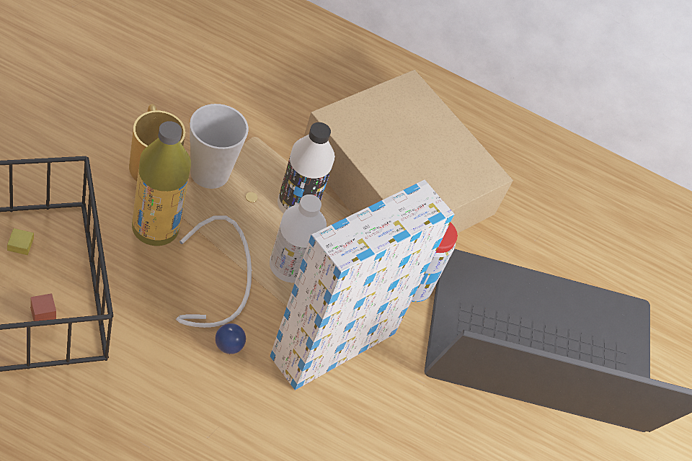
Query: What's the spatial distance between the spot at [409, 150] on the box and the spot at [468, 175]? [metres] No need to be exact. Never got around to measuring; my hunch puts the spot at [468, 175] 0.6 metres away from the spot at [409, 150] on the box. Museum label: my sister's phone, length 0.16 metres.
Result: The segment joining the spot at [409, 150] on the box and the spot at [468, 175] has a length of 0.1 metres.
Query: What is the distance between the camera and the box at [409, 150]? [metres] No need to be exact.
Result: In camera coordinates, the box at [409, 150] has a depth of 1.8 metres.
